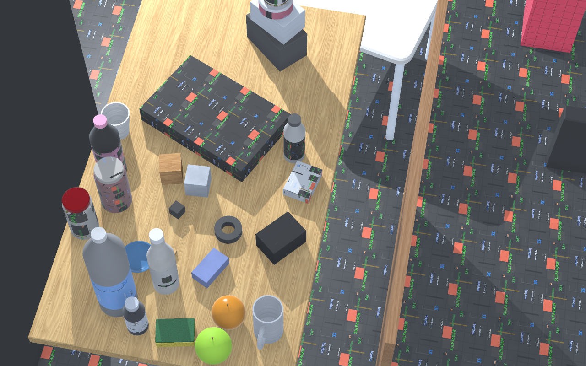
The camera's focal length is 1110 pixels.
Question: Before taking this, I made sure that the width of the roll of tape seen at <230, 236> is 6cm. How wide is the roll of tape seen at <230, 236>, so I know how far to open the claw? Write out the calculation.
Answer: Actual size ≈ 6.0 cm, as given
There's nothing to calculate: the width is 6.0 cm.
